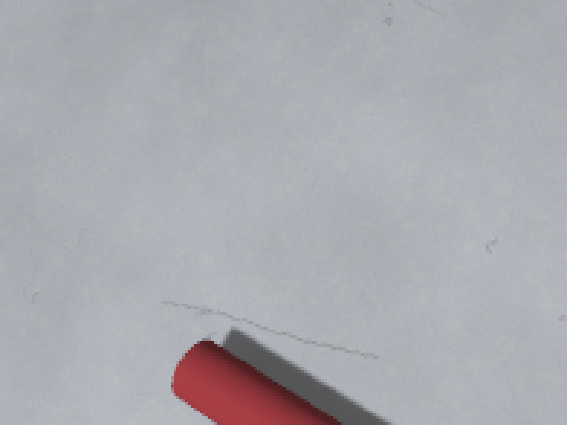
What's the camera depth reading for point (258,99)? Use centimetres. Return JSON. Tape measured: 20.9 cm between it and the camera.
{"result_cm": 20.9}
